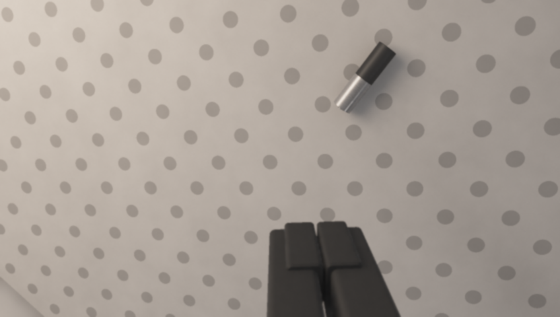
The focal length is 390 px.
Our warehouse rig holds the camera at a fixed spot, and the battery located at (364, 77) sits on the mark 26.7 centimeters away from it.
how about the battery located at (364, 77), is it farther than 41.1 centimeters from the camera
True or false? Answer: False.
